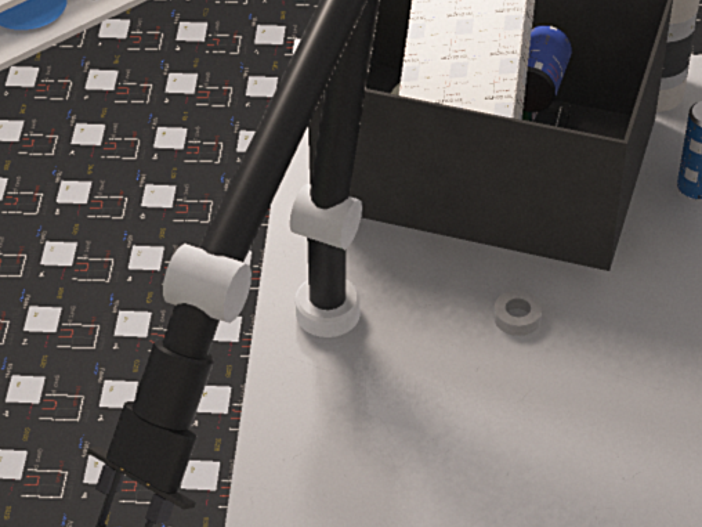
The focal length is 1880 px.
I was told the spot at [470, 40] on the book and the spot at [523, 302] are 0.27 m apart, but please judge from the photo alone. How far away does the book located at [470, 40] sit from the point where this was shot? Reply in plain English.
In camera coordinates, the book located at [470, 40] has a depth of 2.39 m.

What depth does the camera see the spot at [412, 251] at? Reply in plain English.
The range from the camera to the spot at [412, 251] is 2.42 m.

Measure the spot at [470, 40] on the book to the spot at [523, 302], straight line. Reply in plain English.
Going straight from the spot at [470, 40] on the book to the spot at [523, 302] covers 0.34 m.

